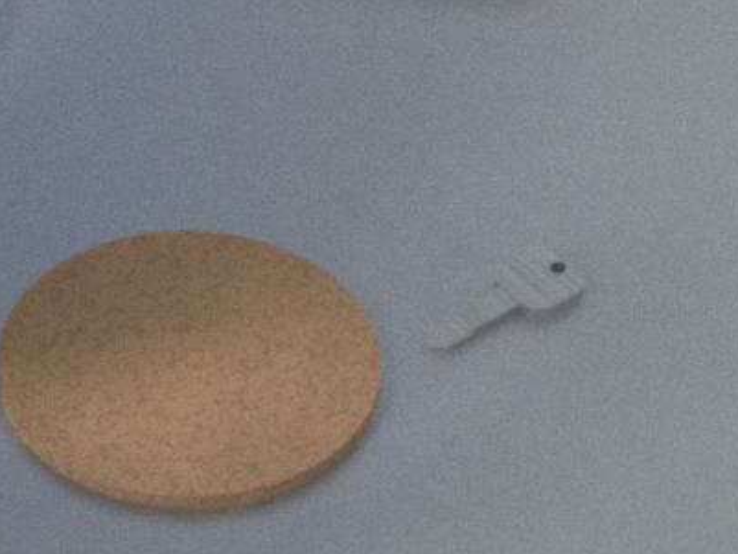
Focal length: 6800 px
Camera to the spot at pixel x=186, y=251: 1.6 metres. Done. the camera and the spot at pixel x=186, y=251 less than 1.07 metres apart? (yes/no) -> No
